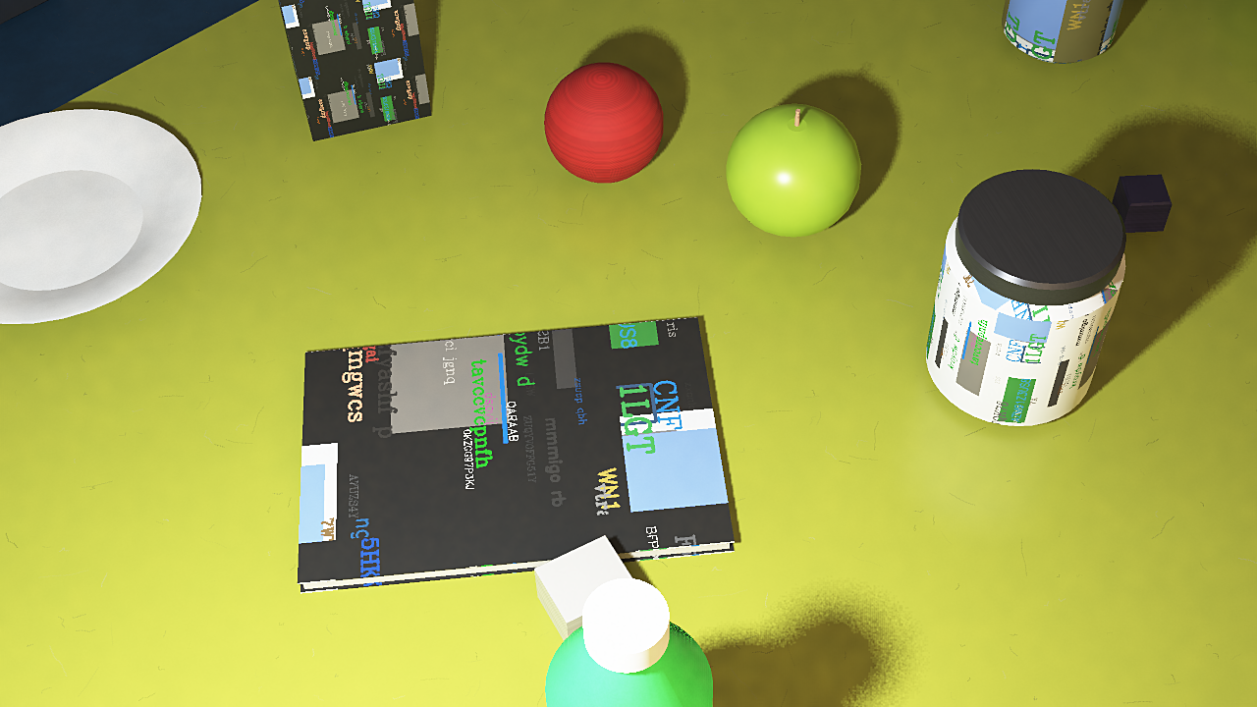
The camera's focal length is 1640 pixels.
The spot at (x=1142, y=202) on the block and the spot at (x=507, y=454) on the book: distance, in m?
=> 0.368 m
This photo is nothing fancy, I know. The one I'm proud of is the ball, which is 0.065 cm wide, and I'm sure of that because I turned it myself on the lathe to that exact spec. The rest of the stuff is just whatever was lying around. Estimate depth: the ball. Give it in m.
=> 0.883 m
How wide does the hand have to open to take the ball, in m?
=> About 0.065 m, going by the photo. Is 0.065 cm a typo?
